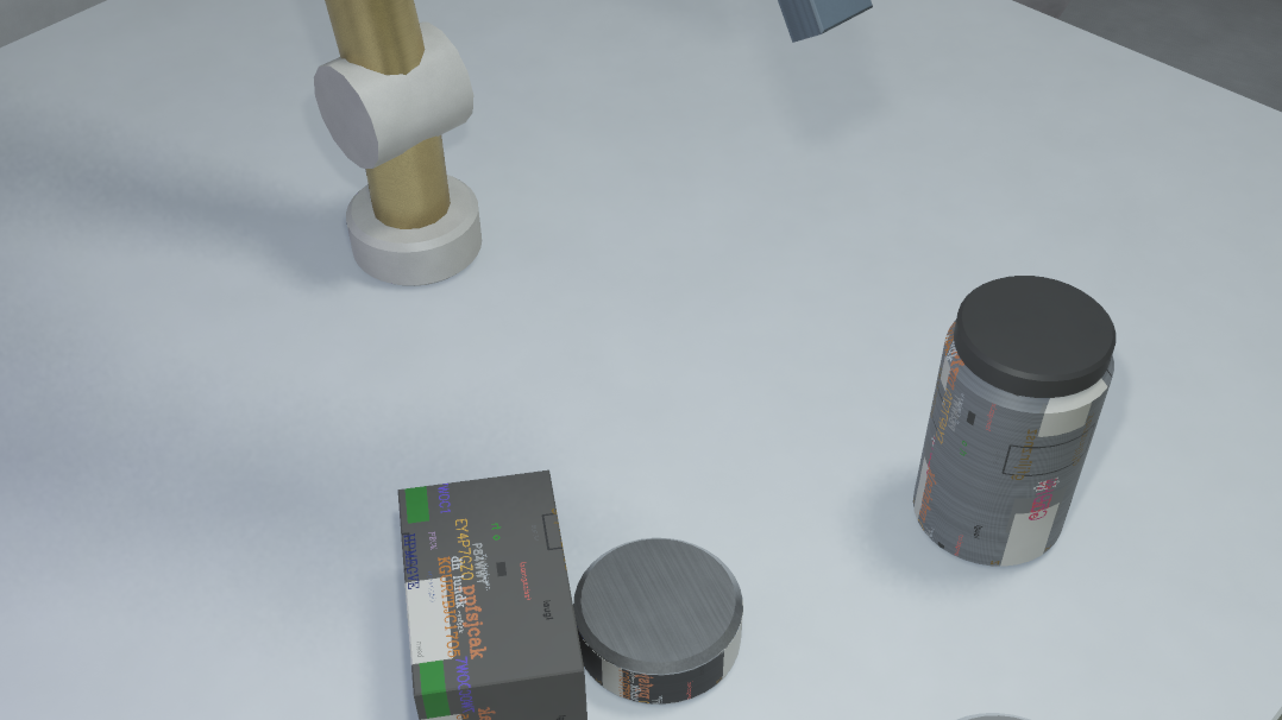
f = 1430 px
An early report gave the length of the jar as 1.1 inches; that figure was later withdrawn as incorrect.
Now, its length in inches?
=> close to 6.1 inches
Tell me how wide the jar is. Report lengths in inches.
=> 3.1 inches, roughly.
